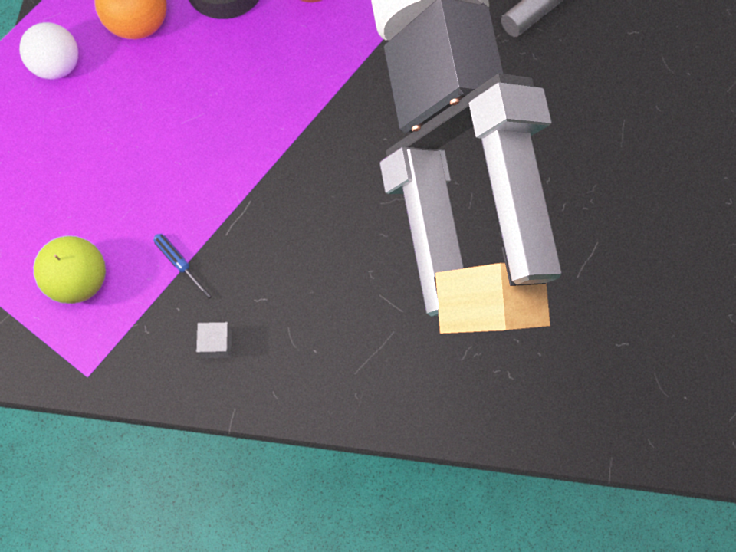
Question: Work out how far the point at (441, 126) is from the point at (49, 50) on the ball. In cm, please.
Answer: 55.6 centimetres

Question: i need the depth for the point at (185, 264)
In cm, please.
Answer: 81.5 centimetres

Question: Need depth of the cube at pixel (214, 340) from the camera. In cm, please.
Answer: 77.5 centimetres

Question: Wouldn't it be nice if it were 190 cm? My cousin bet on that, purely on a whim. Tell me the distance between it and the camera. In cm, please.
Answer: 77.5 centimetres

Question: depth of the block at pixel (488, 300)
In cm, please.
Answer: 41.3 centimetres

